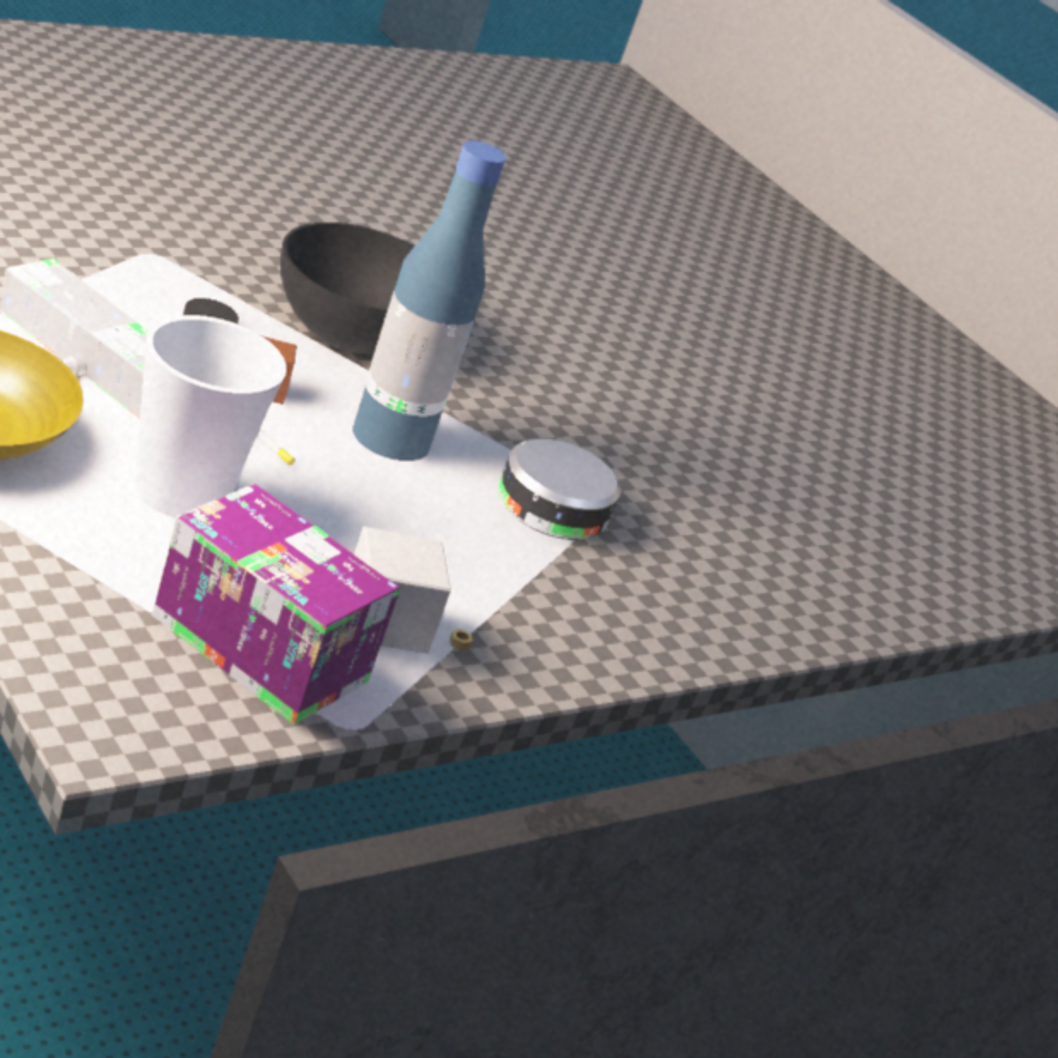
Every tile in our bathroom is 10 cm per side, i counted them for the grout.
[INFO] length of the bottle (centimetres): 23.6
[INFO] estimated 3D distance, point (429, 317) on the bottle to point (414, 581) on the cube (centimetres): 23.6
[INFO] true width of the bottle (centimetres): 5.9
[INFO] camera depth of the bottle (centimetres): 129.1
